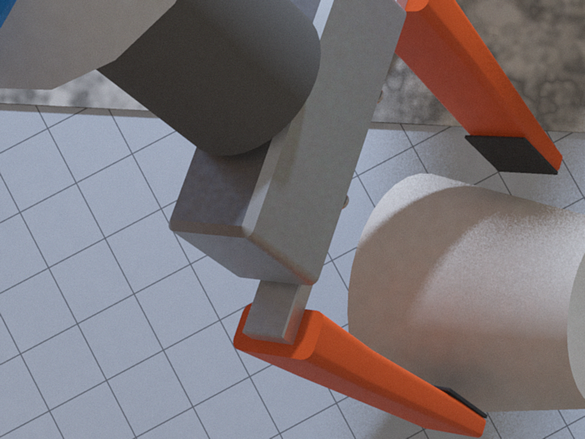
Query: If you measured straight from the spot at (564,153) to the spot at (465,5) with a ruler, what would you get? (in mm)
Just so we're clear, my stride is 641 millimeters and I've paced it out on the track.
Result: About 73 millimeters
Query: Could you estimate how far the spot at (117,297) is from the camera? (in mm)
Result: About 630 millimeters
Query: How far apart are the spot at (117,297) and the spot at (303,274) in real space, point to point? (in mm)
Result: About 211 millimeters
